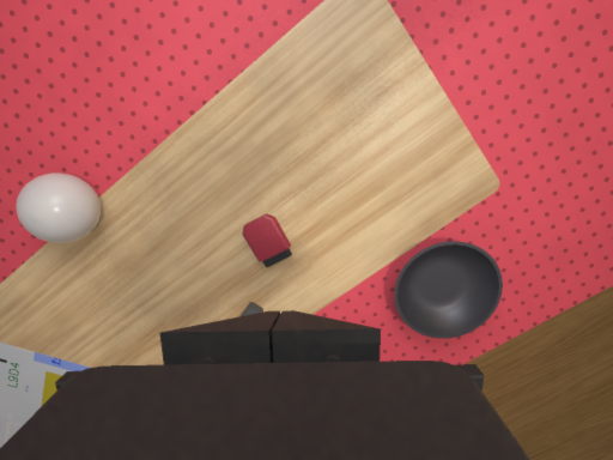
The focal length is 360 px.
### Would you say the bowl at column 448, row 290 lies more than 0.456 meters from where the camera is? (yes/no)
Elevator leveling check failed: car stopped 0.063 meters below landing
No.

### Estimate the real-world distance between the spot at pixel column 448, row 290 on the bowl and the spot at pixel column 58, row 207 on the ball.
0.334 meters.

